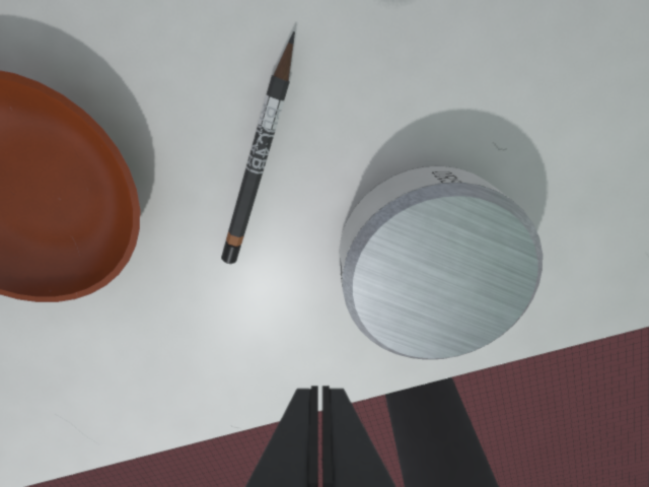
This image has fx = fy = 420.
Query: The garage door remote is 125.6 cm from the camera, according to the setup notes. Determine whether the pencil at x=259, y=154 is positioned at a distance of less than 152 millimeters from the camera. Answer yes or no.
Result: No
